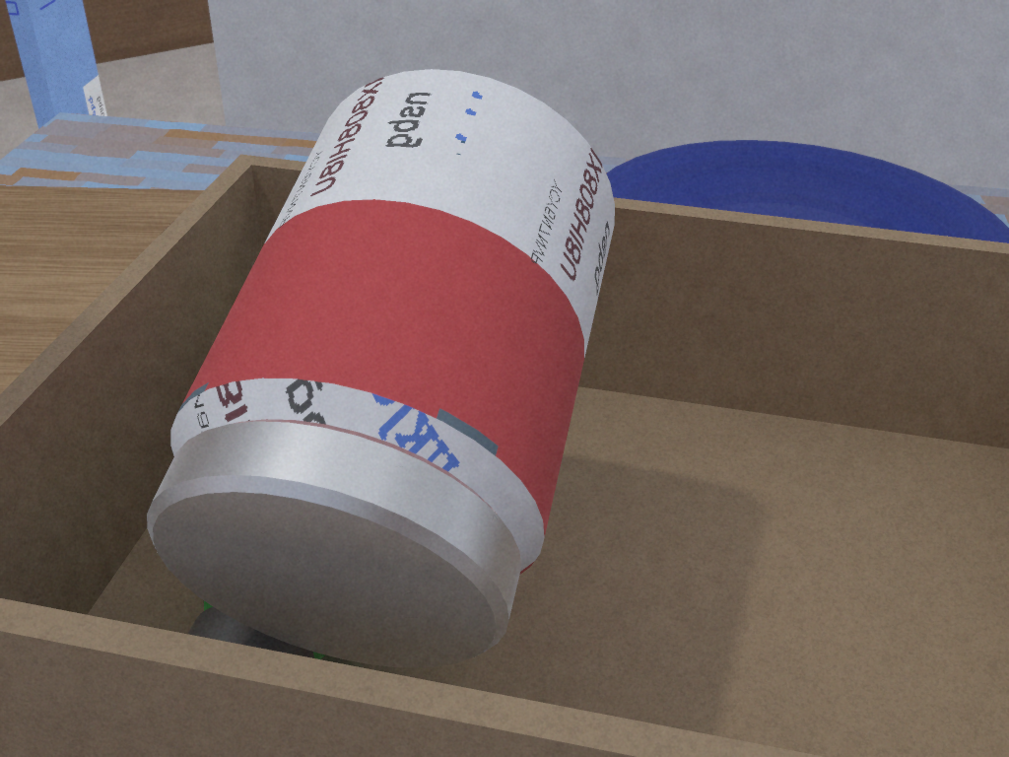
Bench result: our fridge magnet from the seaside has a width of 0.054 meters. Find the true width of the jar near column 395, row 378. 0.071 meters
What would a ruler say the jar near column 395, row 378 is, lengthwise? 0.128 meters
